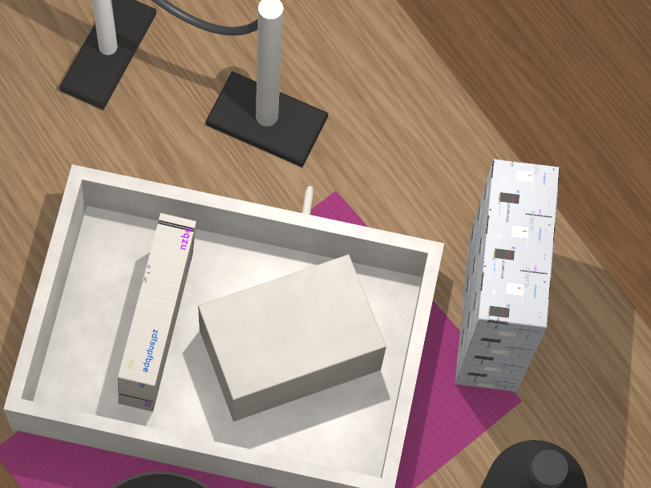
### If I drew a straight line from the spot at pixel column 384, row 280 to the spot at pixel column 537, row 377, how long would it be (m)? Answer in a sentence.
From the spot at pixel column 384, row 280 to the spot at pixel column 537, row 377 it is 0.18 m.

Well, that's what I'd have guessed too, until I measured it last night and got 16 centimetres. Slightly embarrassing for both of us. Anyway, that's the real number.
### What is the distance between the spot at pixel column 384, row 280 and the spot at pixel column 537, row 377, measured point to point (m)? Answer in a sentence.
The spot at pixel column 384, row 280 and the spot at pixel column 537, row 377 are 0.16 m apart.

